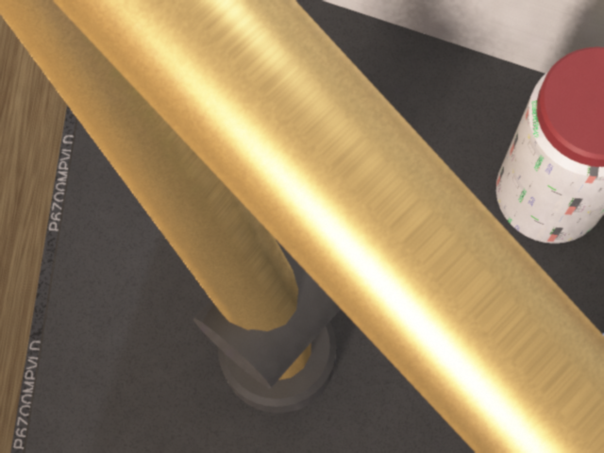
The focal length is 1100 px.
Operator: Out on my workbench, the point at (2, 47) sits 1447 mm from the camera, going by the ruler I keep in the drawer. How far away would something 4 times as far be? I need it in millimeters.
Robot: Going by the figure you gave, it's 5788 mm.
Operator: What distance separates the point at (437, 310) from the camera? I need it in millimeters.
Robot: Depth: 287 mm.
